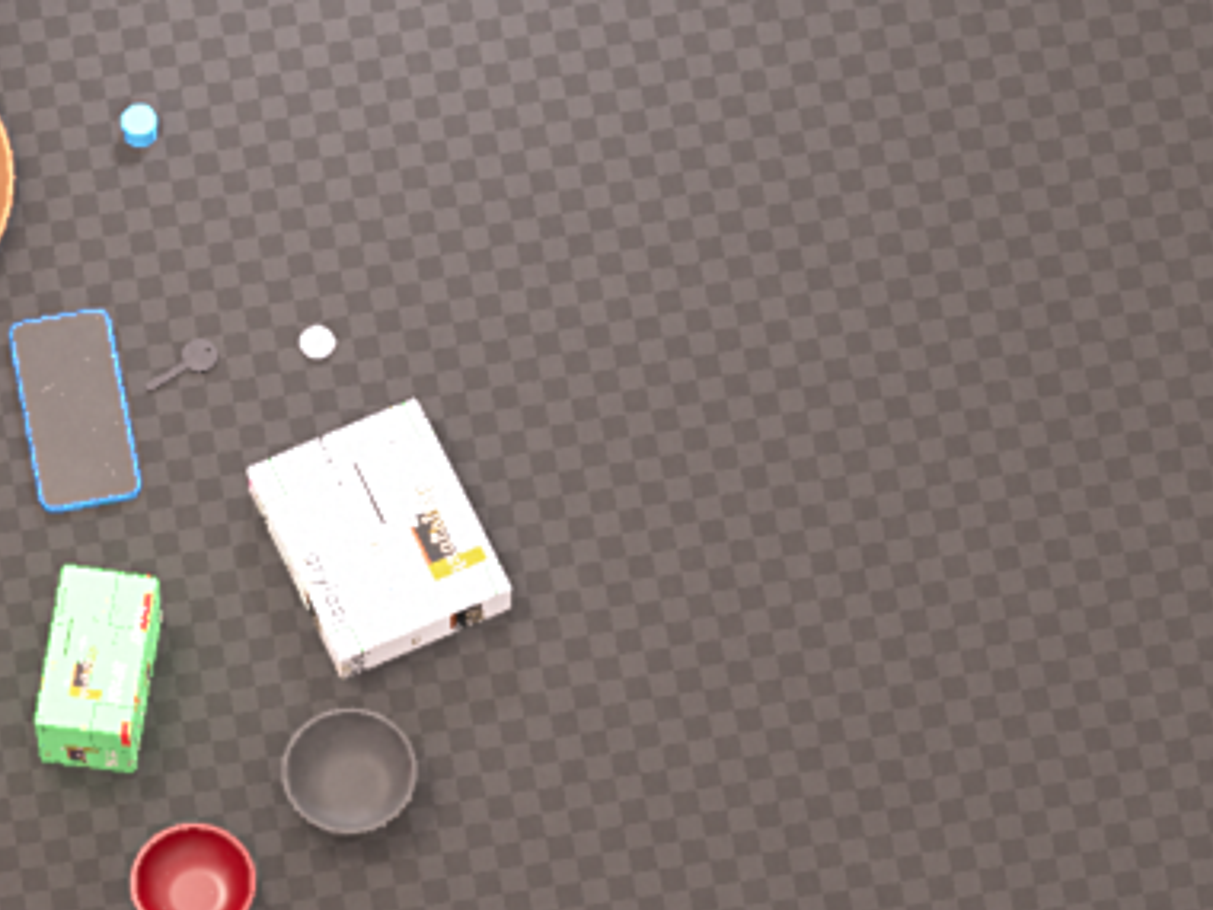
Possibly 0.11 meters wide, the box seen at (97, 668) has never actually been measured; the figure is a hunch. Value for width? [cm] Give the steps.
Distance ≈ 549.3 cm
Opposite edges: (49, 660), (147, 677)
Apparent span = √((147 - 49)² + (677 - 660)²) = 99 px
Focal length ≈ 7790 px
True span = distance · apparent span / focal length = 549.3 · 99 / 7790 = 7.0 cm
